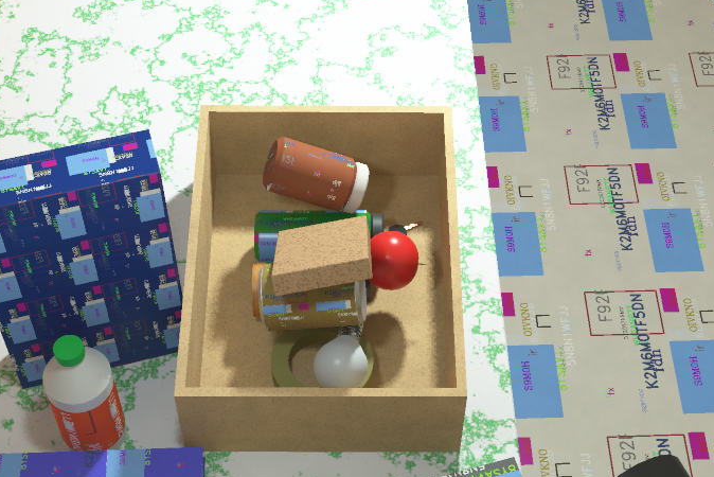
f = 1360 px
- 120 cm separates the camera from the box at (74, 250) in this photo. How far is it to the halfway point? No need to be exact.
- Going by the figure you gave, it's 60 cm.
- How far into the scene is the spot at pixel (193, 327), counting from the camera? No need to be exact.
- Depth: 129 cm.
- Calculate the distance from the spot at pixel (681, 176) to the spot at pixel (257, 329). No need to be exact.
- Straight line: 132 cm.
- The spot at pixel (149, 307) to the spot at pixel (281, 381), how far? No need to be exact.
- Straight line: 15 cm.
